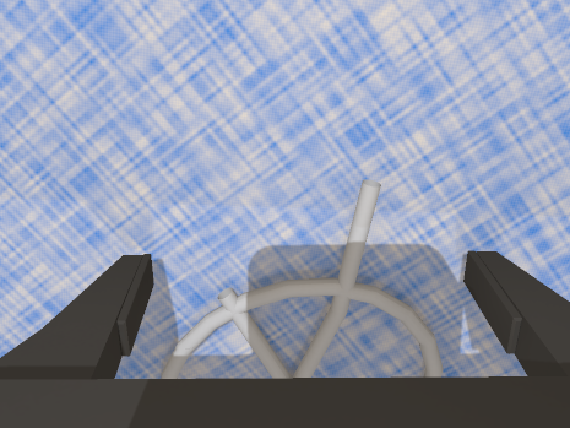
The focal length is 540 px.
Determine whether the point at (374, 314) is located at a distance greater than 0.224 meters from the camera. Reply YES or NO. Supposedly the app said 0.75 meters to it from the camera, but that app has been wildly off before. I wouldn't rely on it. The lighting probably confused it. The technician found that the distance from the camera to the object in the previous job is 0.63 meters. NO
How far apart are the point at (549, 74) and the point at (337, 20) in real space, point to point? 0.05 meters
